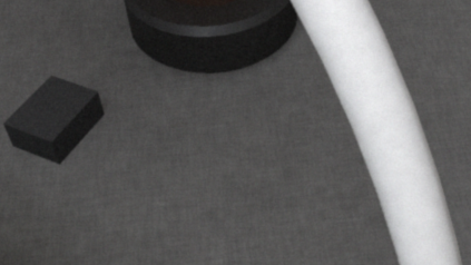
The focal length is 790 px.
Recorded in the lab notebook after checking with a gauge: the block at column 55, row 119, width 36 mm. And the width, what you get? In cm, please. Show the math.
True size = 3.6 cm (your figure)
There's nothing to calculate: the width is 3.6 cm.
